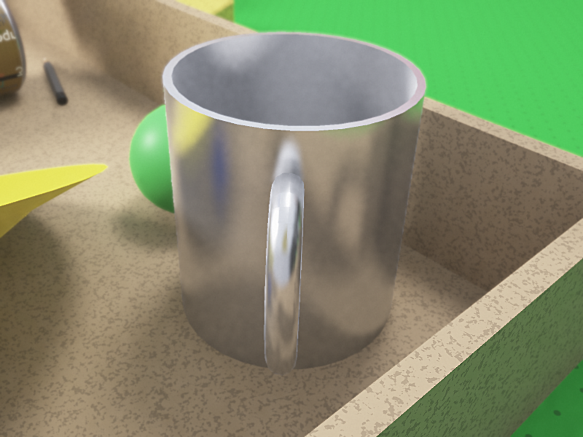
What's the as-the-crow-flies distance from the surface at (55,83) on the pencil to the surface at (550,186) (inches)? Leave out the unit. 13.6
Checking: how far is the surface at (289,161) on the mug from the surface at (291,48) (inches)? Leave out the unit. 3.5
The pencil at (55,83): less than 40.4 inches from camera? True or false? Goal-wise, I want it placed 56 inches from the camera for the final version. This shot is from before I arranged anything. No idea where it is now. True
